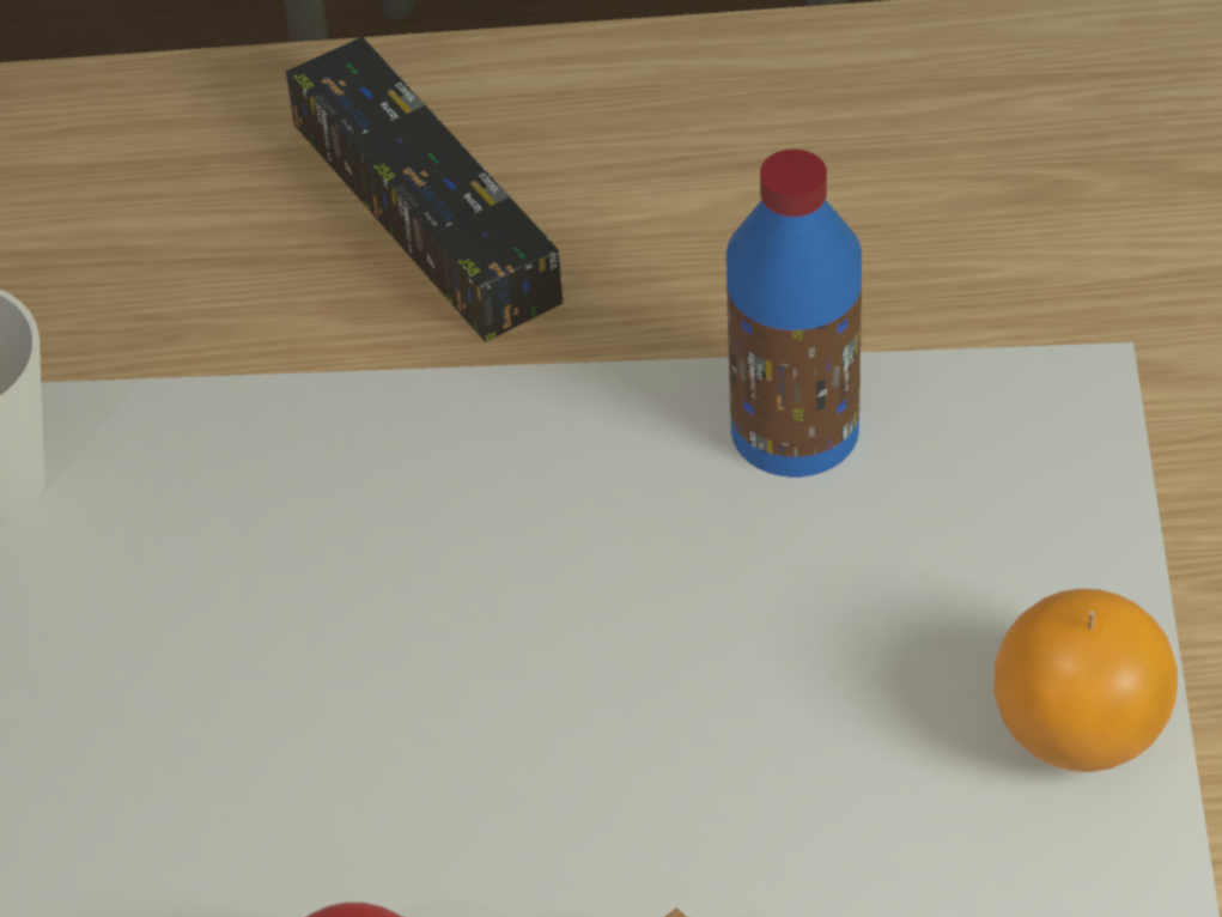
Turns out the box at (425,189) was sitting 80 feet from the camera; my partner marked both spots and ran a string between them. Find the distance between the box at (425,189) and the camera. About 5.6 feet, going by the photo. Is 80 feet a typo?
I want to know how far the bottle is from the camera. 5.2 feet.
